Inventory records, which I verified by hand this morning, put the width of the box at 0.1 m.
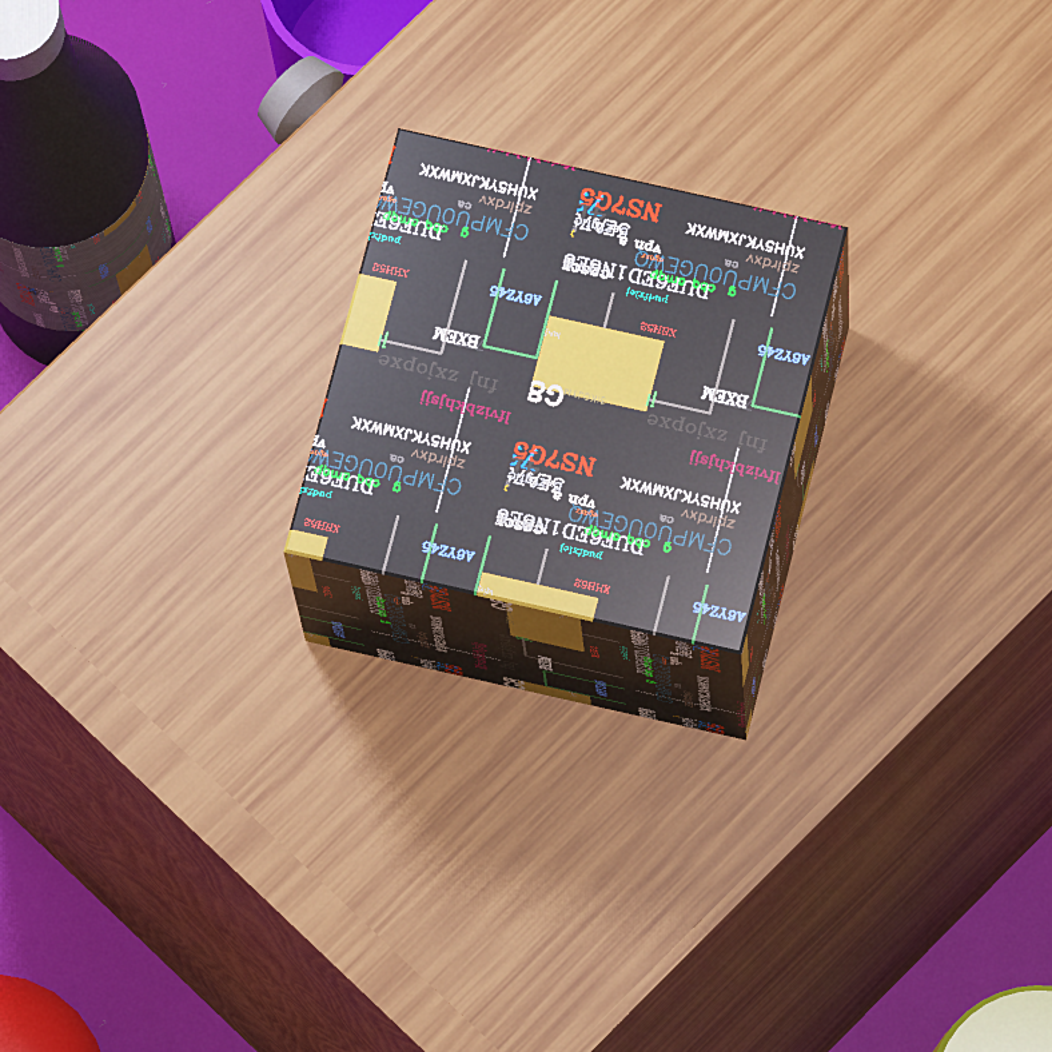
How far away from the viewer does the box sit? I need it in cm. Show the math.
True size = 10.0 cm (given)
Edge pixels: (332, 379), (808, 486)
Apparent size = sqrt((808 - 332)^2 + (486 - 379)^2) = 488 px
Focal length: about 7560 px
Depth = focal length * true size / apparent size = 7560 * 10.0 / 488 = 154.9 cm
